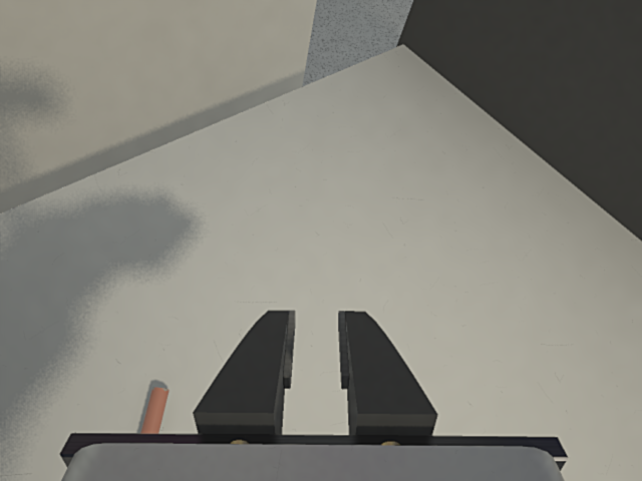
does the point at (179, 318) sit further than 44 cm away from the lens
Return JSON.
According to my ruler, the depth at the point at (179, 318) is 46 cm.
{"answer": true}
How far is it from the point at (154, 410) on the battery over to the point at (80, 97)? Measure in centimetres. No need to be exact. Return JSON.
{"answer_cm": 62}
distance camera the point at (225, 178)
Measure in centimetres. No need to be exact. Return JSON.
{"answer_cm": 57}
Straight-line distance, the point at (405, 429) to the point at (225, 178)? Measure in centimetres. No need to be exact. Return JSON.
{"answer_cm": 50}
